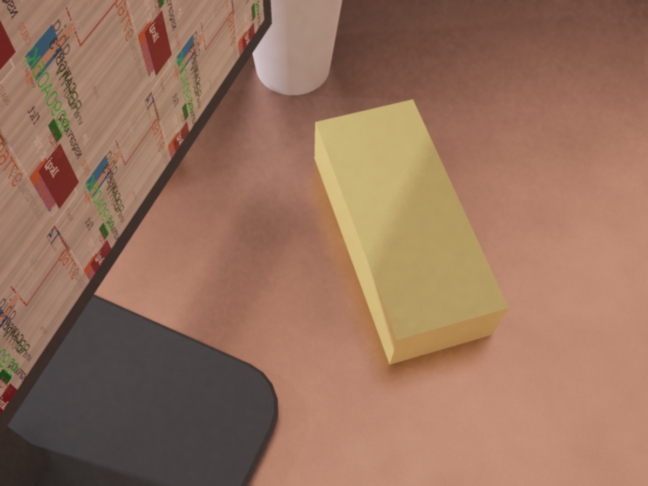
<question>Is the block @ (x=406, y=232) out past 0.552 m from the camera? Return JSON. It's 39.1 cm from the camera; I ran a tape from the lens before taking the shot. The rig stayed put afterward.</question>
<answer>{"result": false}</answer>
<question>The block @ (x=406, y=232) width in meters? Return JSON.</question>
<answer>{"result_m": 0.066}</answer>
